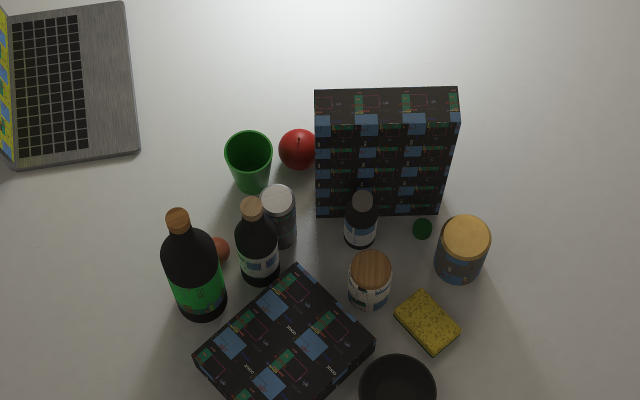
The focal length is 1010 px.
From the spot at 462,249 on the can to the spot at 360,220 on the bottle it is 0.15 m.
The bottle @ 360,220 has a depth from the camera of 1.48 m.
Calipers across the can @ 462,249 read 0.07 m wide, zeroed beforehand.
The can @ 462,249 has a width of 0.07 m.
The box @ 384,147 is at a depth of 1.36 m.
